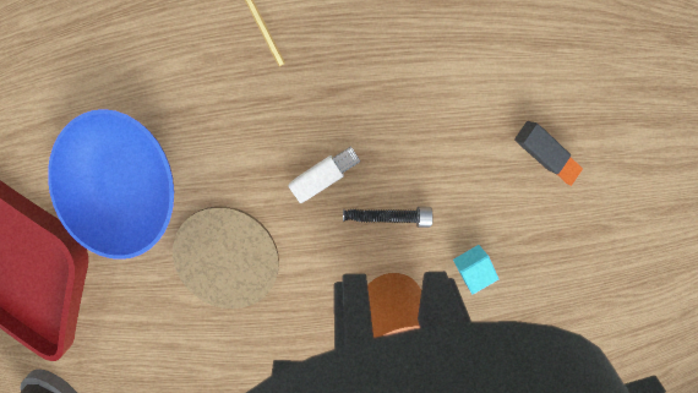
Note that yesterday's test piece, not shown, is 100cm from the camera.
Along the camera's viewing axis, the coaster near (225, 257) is 29.4cm out.
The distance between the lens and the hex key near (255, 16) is 24.9cm.
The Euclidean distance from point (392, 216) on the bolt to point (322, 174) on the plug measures 5.7cm.
